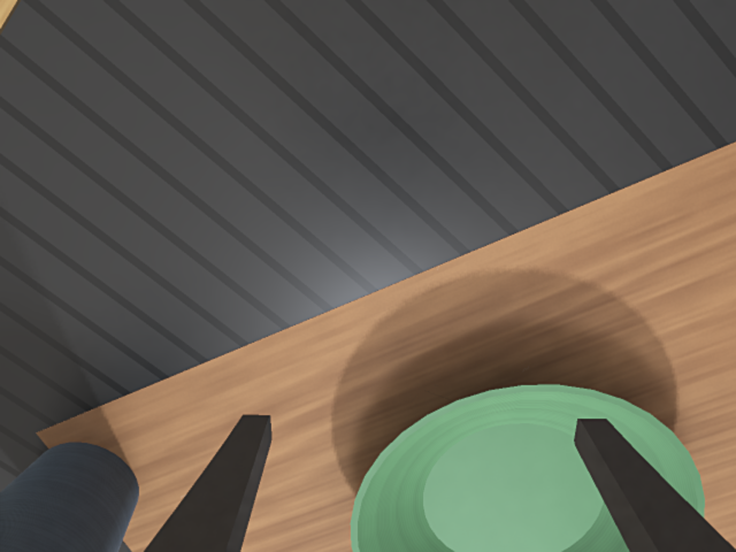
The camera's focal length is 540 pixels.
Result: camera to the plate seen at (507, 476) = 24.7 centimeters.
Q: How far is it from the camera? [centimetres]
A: 24.7
